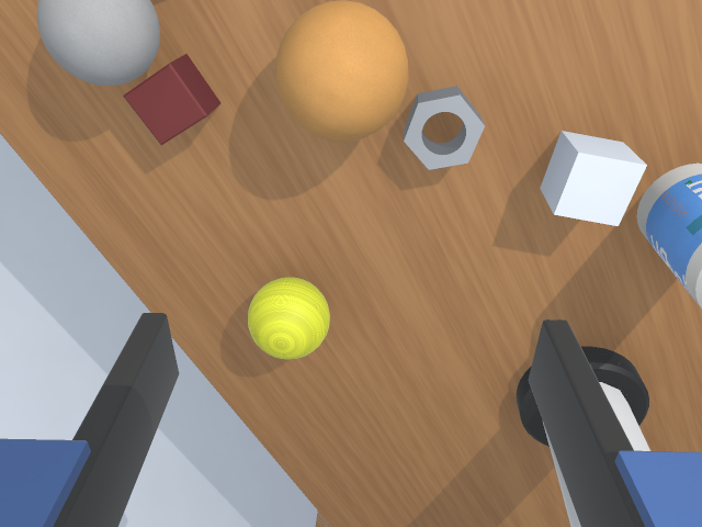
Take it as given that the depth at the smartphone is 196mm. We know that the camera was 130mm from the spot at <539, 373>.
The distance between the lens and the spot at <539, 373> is 130mm.
